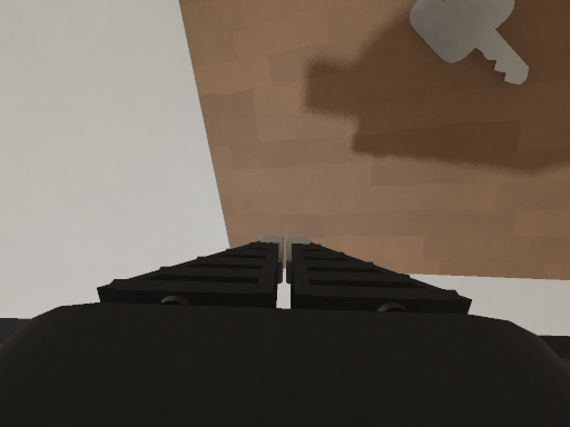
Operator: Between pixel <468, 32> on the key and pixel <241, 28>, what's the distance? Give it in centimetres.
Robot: 9.2 centimetres
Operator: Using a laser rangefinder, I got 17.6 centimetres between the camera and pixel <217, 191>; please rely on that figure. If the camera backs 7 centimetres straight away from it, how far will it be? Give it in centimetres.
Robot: 24.6 centimetres
